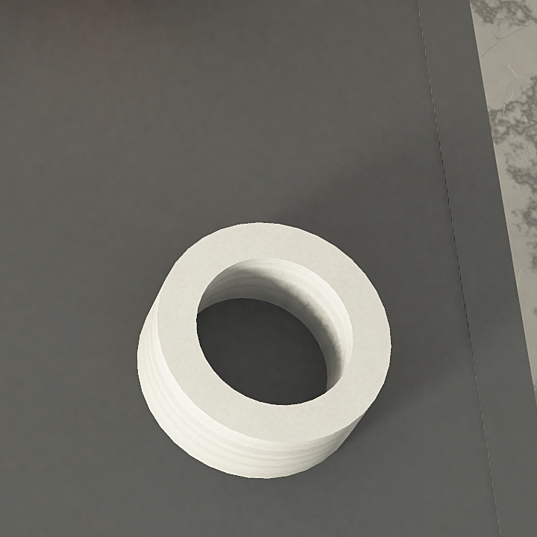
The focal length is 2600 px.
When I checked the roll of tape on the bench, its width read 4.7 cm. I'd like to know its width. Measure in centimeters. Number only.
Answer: 4.7
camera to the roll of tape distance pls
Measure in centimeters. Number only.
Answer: 53.2
